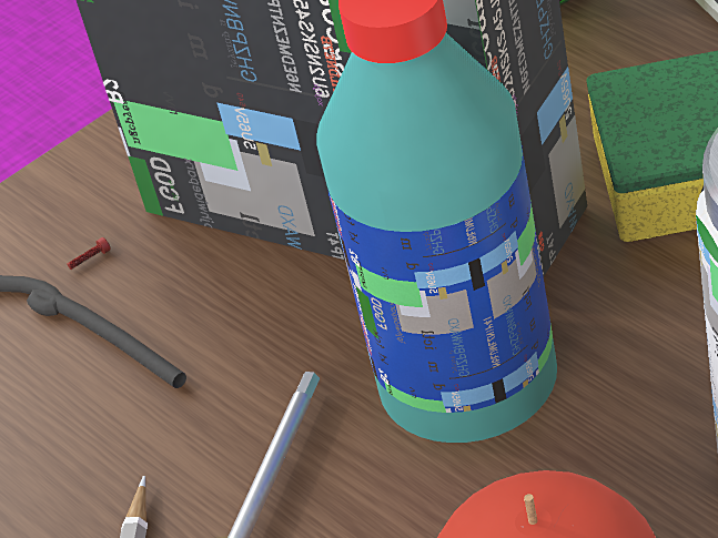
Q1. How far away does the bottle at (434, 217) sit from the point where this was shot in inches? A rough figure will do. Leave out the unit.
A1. 25

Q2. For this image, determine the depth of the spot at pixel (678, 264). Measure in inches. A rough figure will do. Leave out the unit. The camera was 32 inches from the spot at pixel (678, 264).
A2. 32

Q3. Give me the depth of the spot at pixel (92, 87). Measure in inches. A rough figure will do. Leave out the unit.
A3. 85

